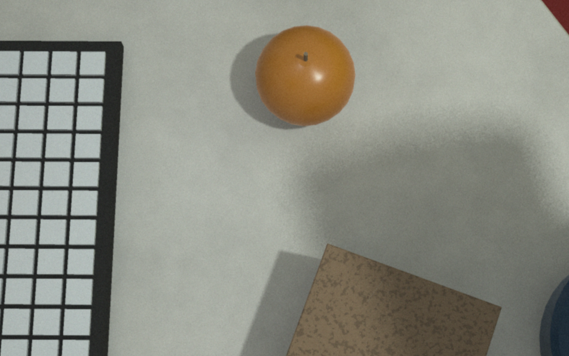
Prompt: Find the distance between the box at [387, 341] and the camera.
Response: That's 21.8 inches.

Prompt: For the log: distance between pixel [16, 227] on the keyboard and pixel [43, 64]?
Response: Estimated: 4.3 inches.

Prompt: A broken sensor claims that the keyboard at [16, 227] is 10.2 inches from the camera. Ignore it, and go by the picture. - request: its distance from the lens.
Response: Its depth is about 24.4 inches.

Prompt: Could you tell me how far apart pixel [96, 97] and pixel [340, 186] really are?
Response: Looks like 6.8 inches.

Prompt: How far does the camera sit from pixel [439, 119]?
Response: It's roughly 25.7 inches from the lens.

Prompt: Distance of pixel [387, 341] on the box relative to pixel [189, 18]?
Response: approx 10.5 inches

